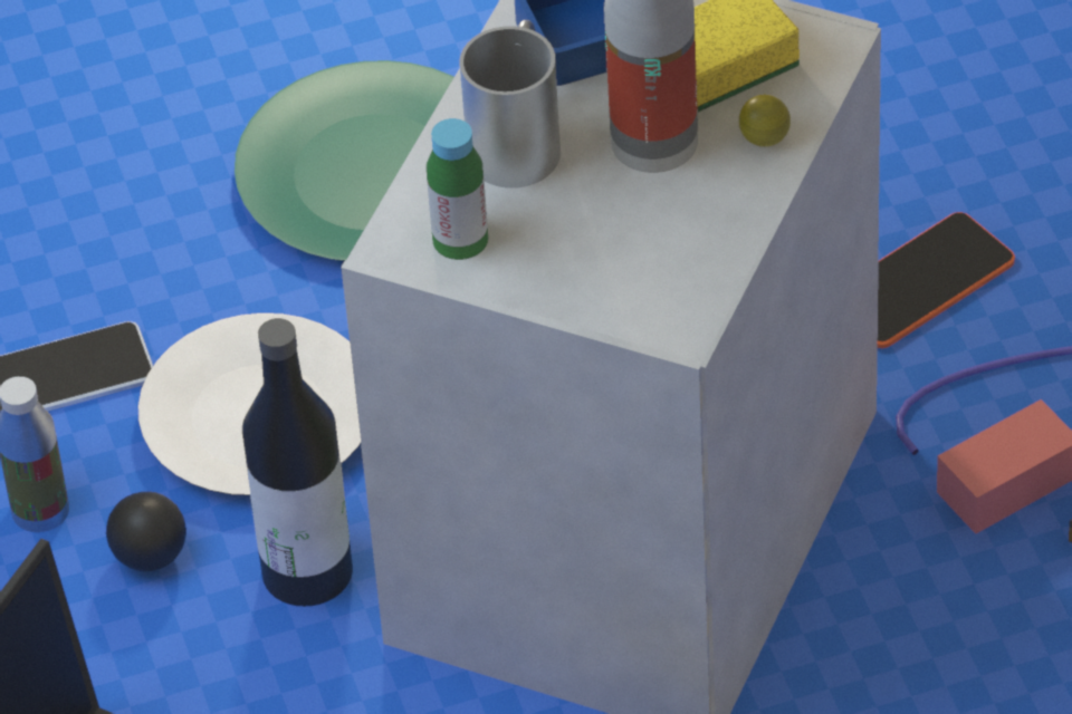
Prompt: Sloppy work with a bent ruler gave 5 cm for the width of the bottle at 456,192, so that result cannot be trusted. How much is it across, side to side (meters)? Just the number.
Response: 0.04

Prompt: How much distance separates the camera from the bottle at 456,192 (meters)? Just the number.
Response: 3.62

